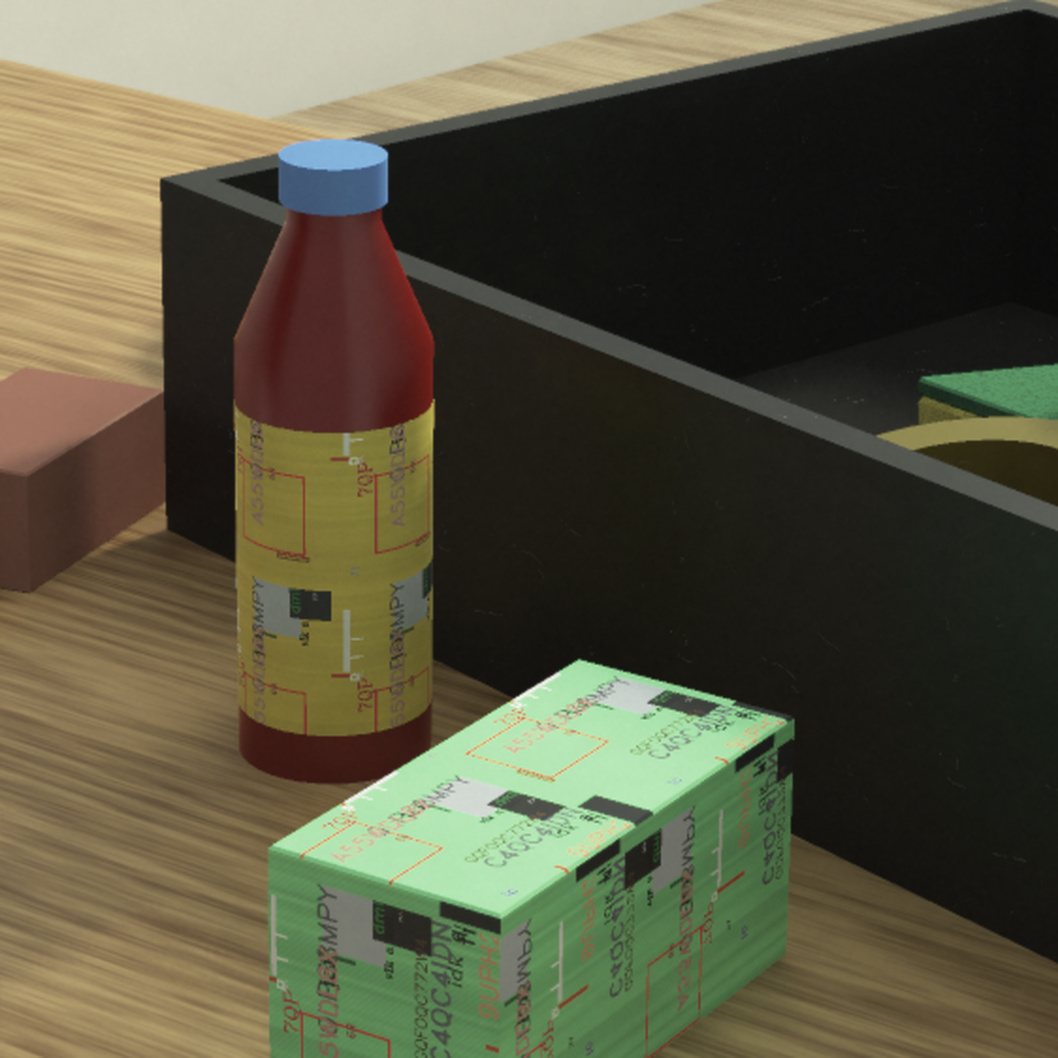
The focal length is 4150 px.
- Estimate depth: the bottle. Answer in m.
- 1.149 metres
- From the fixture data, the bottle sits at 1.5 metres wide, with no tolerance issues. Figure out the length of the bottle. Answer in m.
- 0.184 metres
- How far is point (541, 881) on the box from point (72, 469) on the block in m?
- 0.396 metres
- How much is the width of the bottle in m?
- Roughly 0.054 metres. The 1.5 metres figure must have the wrong number or unit.
